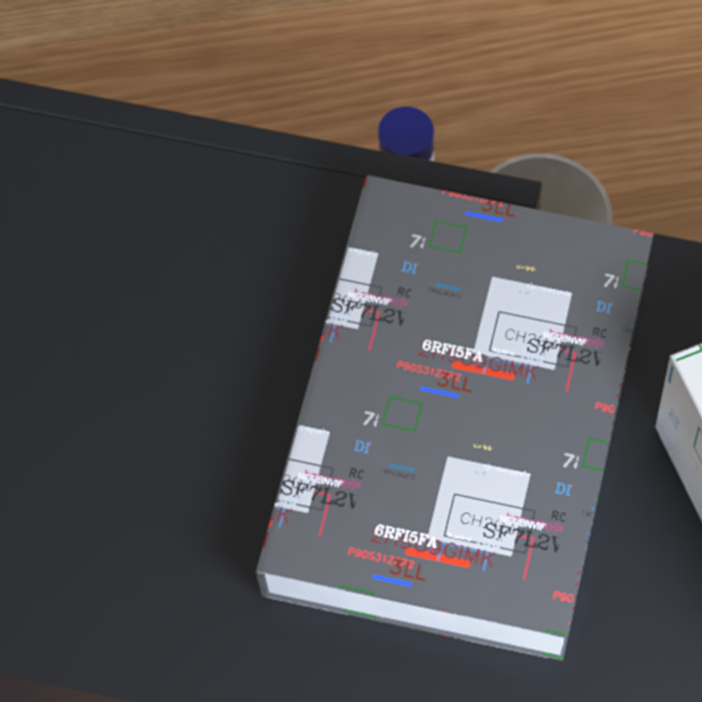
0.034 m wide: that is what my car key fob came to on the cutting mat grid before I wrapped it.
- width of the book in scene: 0.125 m.
